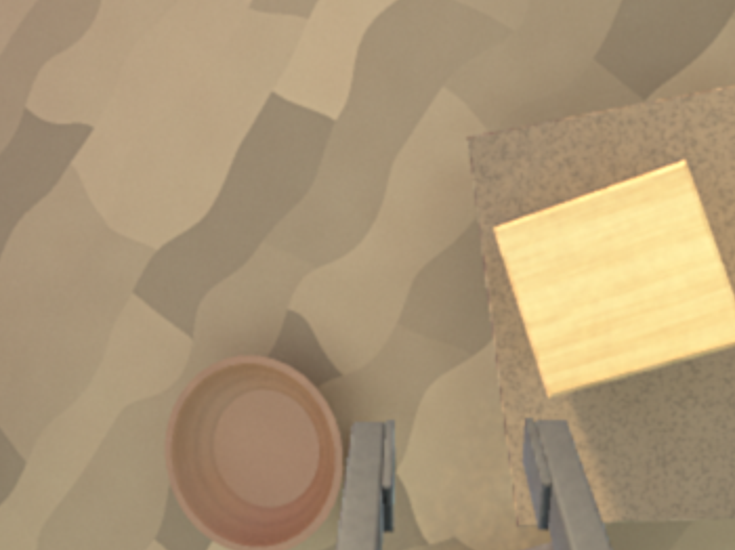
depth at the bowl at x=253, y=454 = 28.3cm.
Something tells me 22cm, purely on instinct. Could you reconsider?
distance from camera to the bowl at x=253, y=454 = 28.3cm.
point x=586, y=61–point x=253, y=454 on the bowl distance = 19.6cm.
